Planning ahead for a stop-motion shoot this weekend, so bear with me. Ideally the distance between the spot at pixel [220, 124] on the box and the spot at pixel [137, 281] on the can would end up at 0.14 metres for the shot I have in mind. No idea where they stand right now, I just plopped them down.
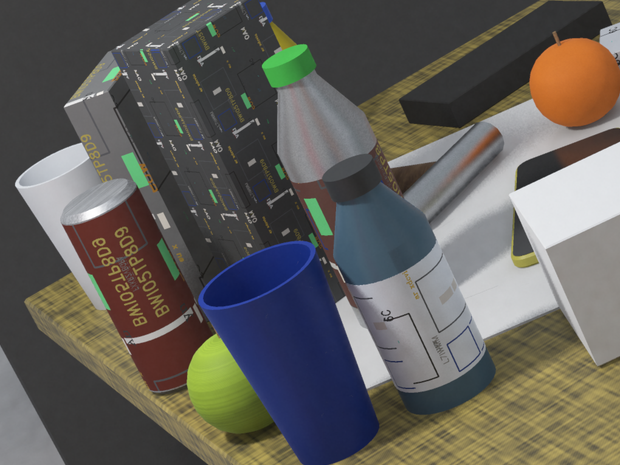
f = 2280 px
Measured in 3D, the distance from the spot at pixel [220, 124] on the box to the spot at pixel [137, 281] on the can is 0.11 metres.
